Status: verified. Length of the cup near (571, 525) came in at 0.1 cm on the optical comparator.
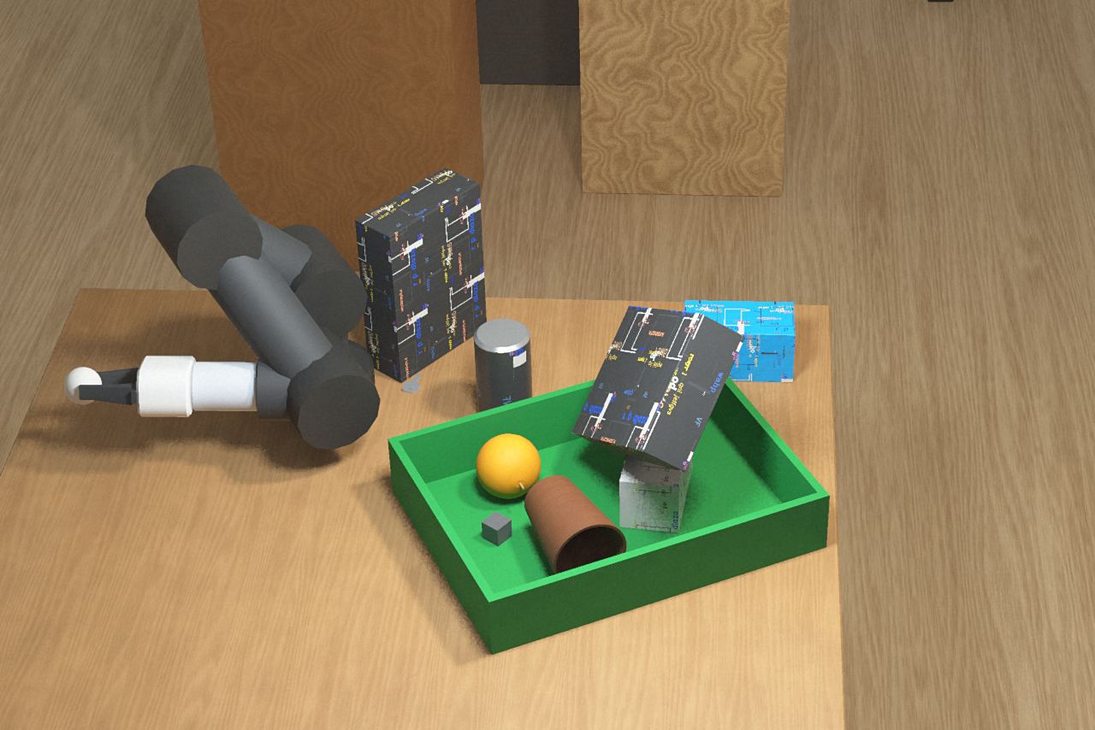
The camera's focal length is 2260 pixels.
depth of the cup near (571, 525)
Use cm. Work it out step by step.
0.1 cm can't be right, so I'll go by the picture.
Physical size ≈ 10.4 cm
Edge pixels: (553, 475), (592, 562)
Apparent size = √((592 - 553)² + (562 - 475)²) = 95 px
Distance from the camera = focal length × physical size / apparent size = 2260 × 10.4 / 95 = 247.4 cm
